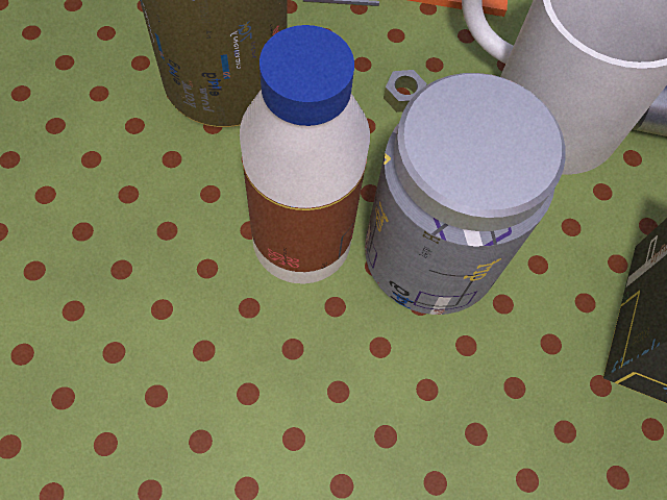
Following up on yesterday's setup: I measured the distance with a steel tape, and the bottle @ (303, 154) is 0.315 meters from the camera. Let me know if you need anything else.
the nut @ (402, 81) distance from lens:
0.498 meters
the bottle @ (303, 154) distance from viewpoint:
0.315 meters
